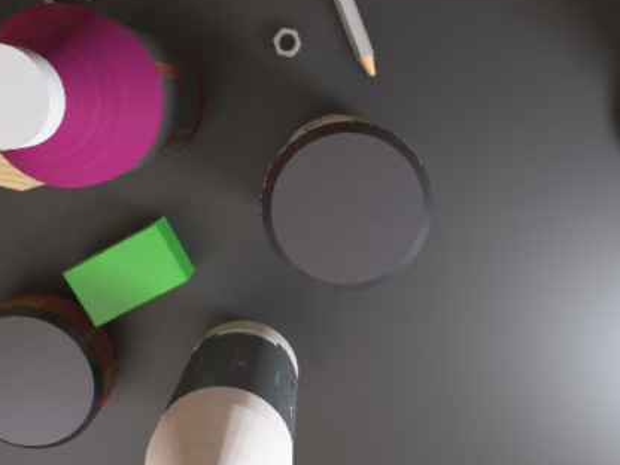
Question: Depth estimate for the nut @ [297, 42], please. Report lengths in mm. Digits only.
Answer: 366

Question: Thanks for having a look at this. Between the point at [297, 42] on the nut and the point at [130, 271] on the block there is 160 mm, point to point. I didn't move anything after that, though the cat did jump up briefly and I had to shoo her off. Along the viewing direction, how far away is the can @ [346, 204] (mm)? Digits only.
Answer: 284

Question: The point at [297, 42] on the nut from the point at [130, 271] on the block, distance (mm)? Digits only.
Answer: 160

